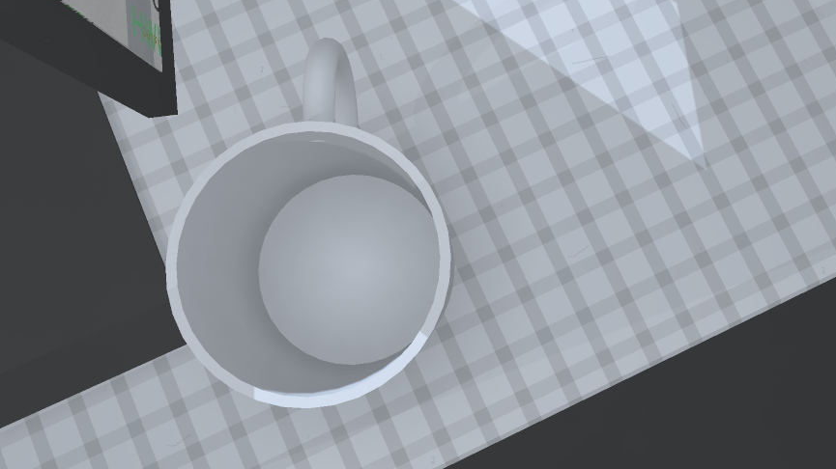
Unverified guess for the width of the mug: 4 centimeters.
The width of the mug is 8 centimeters.
